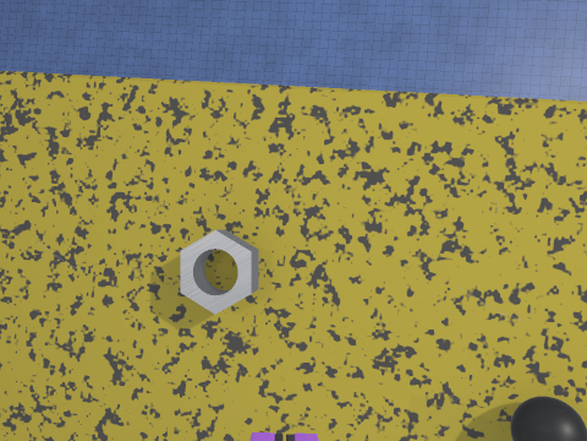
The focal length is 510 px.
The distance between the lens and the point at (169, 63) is 124.3 centimeters.
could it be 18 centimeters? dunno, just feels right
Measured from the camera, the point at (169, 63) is 124.3 centimeters away.
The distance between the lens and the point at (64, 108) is 30.2 centimeters.
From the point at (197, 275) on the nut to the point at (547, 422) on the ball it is 18.5 centimeters.
